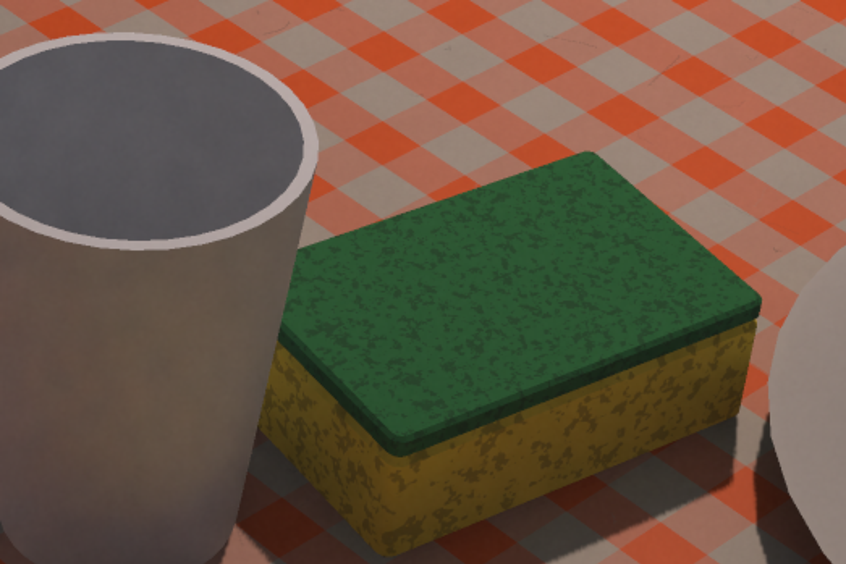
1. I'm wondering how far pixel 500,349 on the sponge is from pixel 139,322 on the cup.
104 mm.
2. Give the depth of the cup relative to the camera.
597 mm.
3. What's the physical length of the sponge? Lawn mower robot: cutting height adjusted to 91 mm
112 mm.
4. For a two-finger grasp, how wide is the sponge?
75 mm.
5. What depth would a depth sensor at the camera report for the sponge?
674 mm.
